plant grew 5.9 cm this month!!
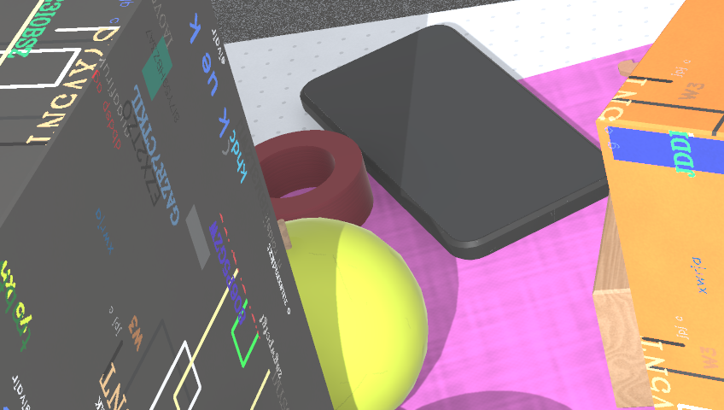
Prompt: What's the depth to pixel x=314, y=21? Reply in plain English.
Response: Looks like 241 cm.

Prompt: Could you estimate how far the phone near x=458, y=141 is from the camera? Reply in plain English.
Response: 93 cm or so.

